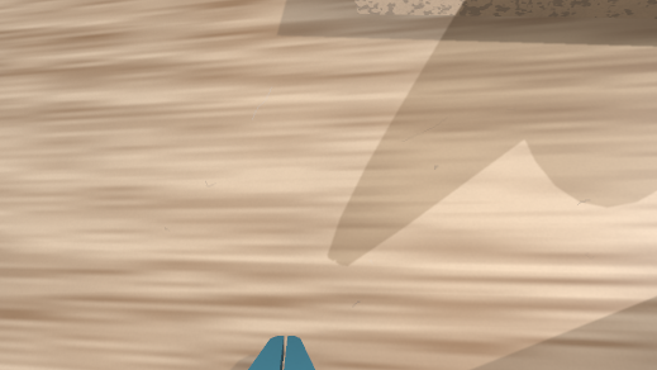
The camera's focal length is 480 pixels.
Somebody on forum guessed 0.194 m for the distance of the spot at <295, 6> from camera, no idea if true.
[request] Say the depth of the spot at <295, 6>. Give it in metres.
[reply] ~0.173 m
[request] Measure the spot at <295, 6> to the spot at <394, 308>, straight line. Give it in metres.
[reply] ~0.111 m
